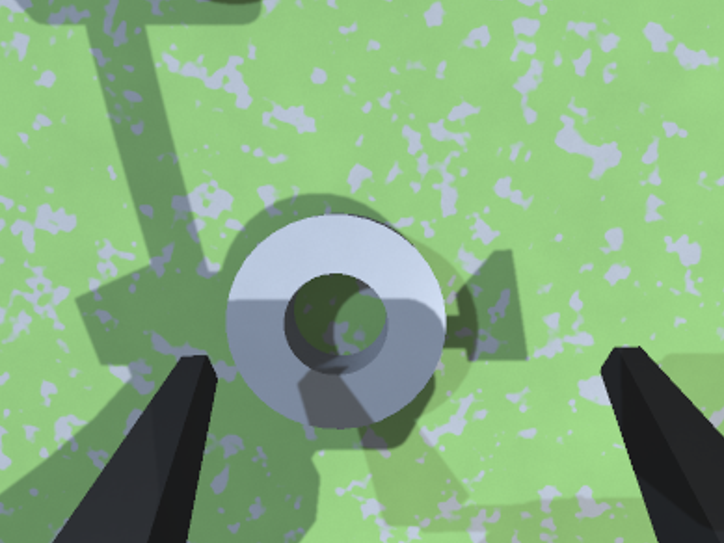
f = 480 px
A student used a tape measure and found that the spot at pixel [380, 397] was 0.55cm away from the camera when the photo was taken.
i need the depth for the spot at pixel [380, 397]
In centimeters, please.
0.55cm can't be right. It looks like about 14.9cm.
